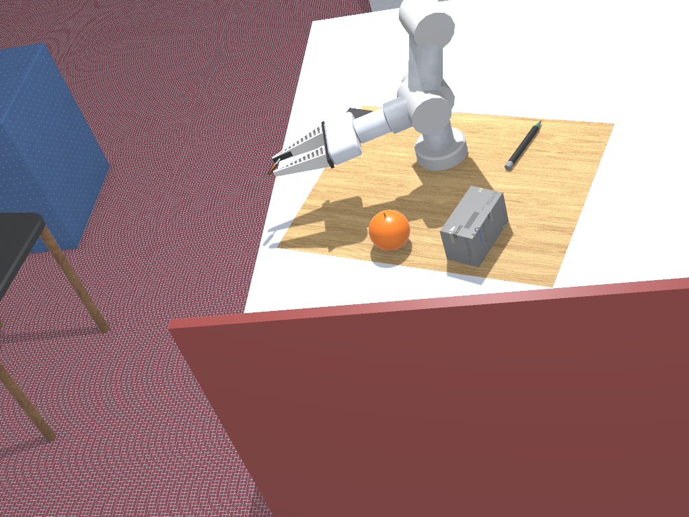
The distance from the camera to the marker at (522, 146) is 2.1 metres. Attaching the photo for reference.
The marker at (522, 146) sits 2.1 metres from the camera.
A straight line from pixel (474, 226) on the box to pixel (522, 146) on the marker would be 0.3 metres long.
